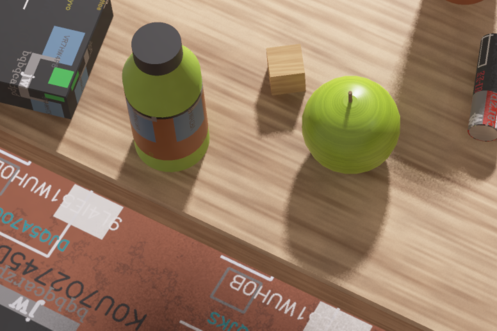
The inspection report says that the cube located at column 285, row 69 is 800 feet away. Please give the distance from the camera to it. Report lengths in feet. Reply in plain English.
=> It looks closer to 4 feet, so I'd double-check that 800 feet.
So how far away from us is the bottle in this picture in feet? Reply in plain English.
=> Depth: 4 feet.
